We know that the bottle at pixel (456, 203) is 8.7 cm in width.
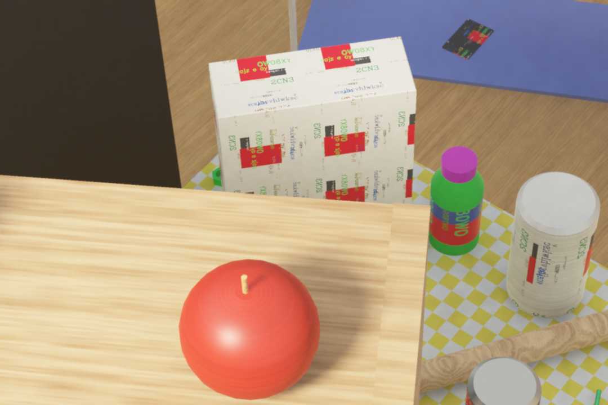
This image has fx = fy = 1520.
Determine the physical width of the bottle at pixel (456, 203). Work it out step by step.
Real size ≈ 8.7 cm, as given
No estimate is needed, so the answer is 8.7 cm.
